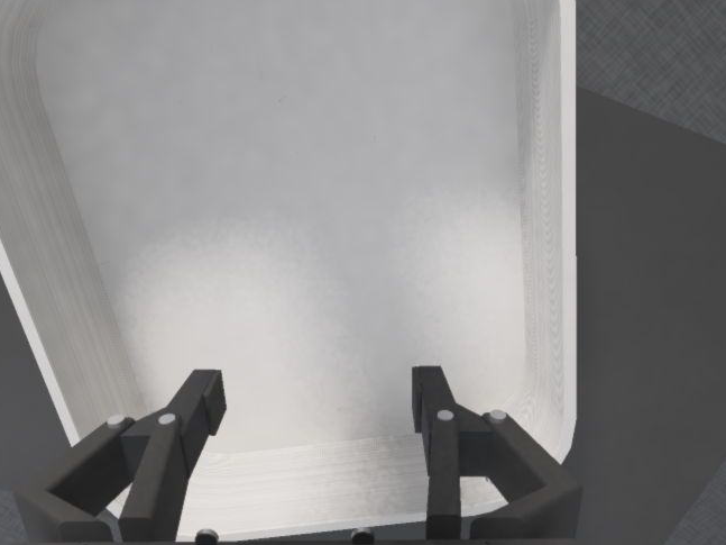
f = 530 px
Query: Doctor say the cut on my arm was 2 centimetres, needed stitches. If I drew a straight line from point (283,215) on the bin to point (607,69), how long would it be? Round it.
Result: 19 centimetres
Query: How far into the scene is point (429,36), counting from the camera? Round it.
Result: 26 centimetres
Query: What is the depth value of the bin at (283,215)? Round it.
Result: 30 centimetres
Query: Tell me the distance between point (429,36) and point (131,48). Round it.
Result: 15 centimetres
